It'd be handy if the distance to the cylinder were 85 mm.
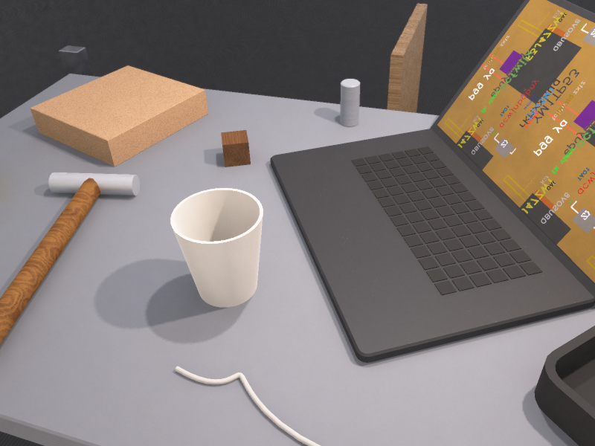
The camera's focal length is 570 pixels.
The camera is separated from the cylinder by 830 mm.
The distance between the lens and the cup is 519 mm.
